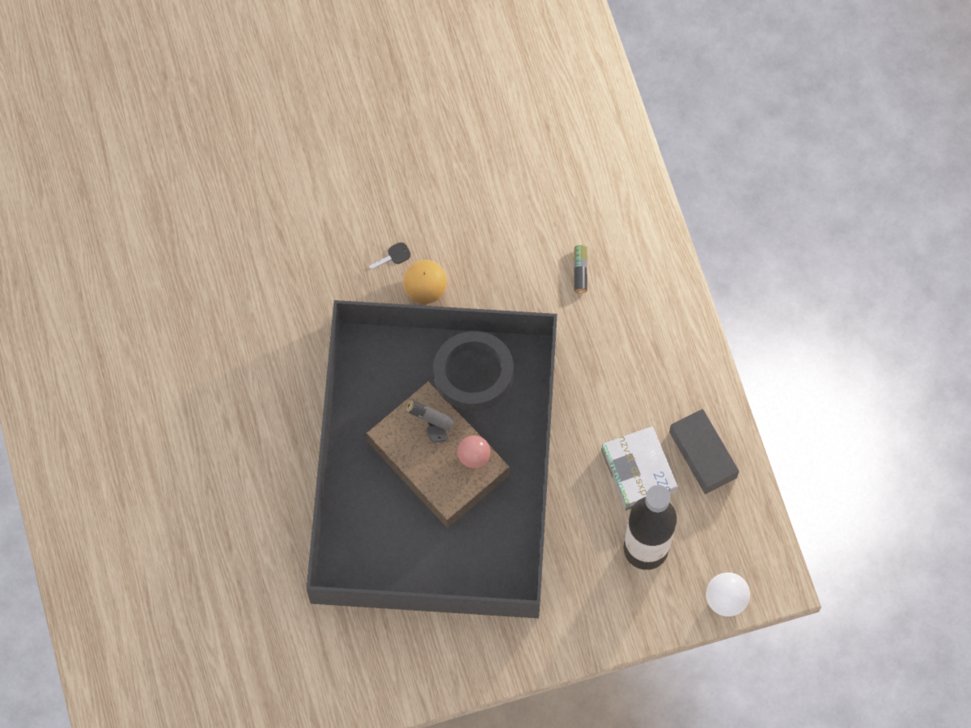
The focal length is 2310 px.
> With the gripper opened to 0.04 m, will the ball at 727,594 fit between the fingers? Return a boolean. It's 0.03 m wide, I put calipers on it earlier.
True
